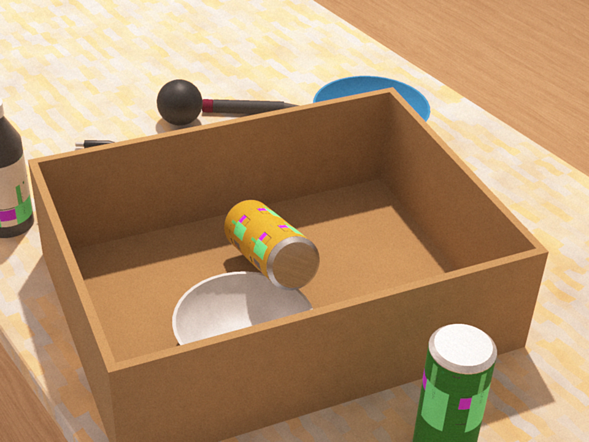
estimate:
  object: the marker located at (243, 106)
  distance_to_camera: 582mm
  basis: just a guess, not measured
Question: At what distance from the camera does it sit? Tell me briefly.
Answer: Looks like 1267mm.

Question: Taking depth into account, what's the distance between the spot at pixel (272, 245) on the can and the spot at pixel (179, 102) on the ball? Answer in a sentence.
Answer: That's roughly 349mm.

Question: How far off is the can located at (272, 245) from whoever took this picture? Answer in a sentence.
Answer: I'd estimate 929mm.

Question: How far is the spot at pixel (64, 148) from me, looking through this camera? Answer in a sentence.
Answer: I'd estimate 1205mm.

